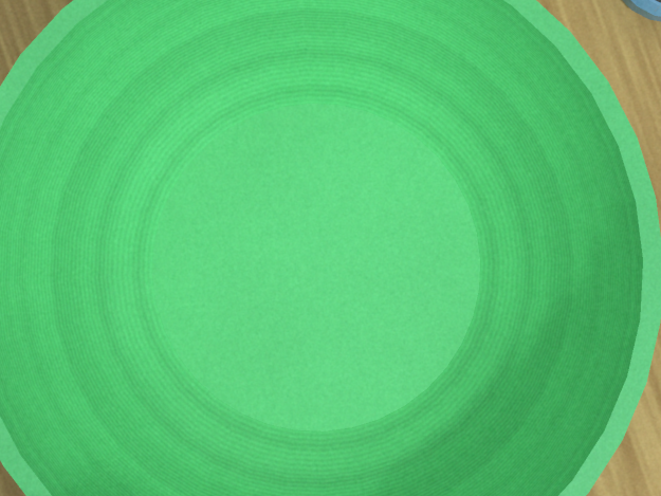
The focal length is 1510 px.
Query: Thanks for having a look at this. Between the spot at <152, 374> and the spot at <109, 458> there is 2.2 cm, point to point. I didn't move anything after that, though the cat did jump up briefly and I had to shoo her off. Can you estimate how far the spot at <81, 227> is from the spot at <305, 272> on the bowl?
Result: 4.6 cm
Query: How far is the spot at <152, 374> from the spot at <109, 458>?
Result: 2.2 cm
